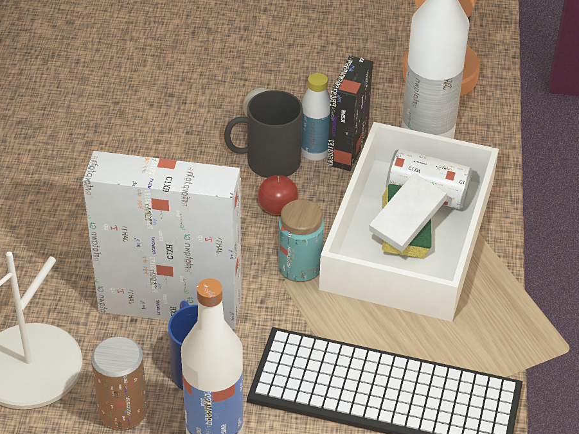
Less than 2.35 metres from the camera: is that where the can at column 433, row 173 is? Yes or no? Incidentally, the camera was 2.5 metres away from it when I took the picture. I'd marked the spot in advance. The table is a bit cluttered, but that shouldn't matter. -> No
